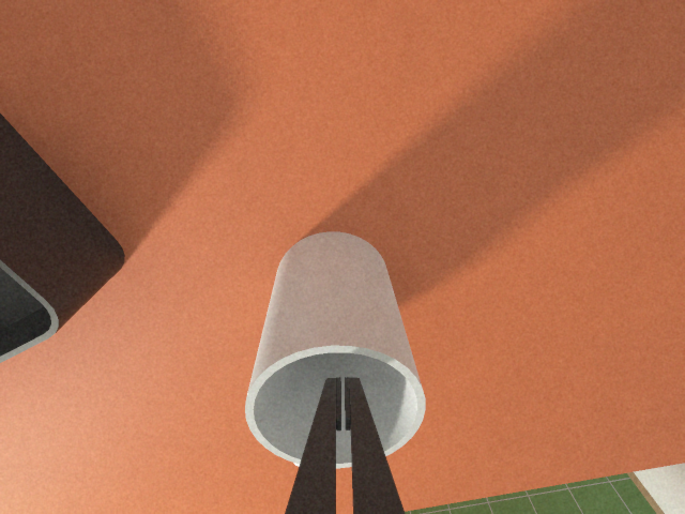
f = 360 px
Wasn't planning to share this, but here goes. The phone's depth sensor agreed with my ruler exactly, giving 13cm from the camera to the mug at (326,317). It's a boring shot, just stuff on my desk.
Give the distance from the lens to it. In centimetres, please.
13 cm

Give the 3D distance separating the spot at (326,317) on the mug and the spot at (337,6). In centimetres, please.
12.8 cm

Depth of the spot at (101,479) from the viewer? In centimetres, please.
29.4 cm

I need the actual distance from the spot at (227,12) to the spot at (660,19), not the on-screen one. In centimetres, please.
18.8 cm

